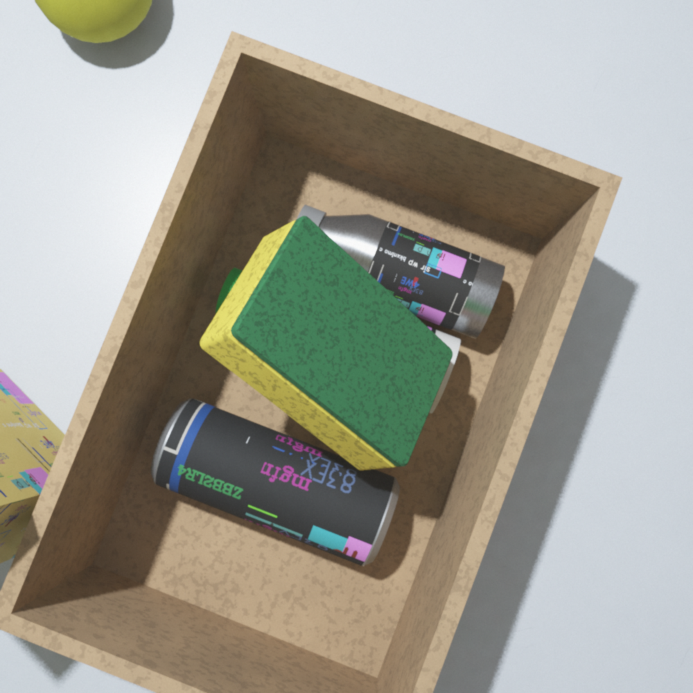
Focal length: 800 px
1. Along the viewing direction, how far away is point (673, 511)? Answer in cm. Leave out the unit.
48.8
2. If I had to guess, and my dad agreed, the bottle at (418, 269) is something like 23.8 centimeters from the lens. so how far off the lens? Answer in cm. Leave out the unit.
45
